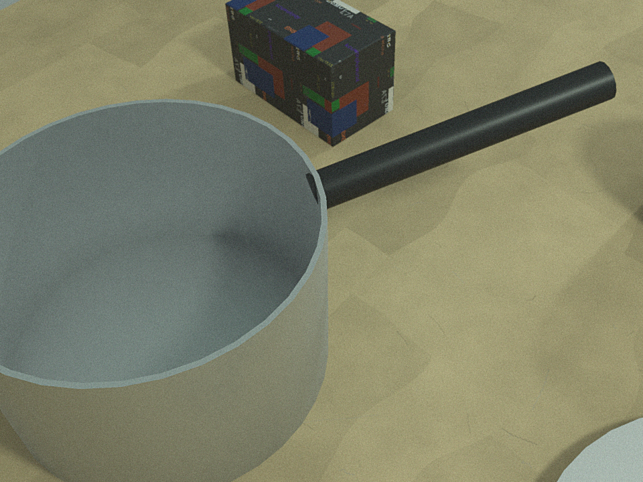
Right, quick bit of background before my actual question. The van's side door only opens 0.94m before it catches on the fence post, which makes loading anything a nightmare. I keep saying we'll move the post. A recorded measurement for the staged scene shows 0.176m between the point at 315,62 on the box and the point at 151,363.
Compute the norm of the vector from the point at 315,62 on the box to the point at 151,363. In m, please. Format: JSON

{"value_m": 0.176}

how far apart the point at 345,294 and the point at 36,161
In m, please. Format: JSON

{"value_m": 0.149}

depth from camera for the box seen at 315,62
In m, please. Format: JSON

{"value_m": 0.412}

